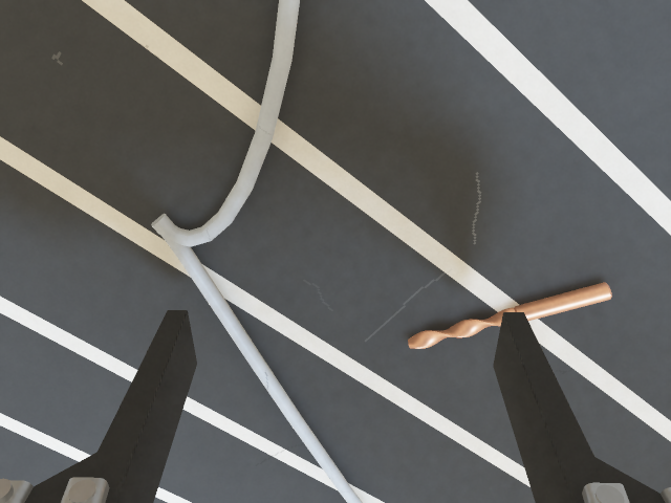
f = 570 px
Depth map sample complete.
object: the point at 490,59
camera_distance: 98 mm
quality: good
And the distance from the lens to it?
98 mm.
